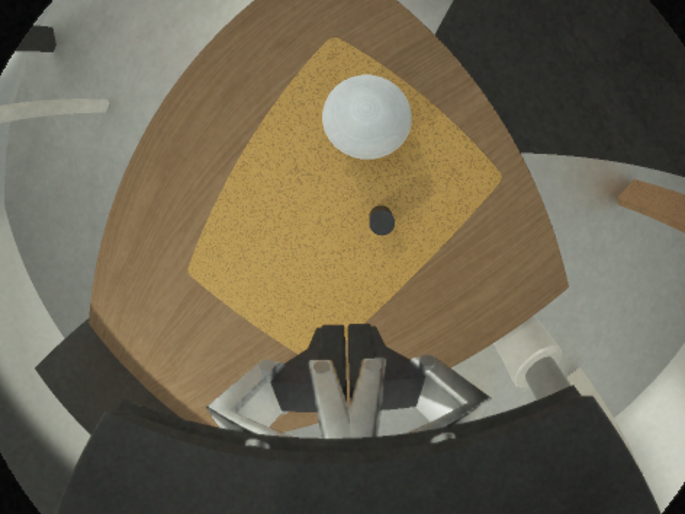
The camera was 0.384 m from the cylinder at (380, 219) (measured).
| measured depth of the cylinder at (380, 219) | 0.384 m |
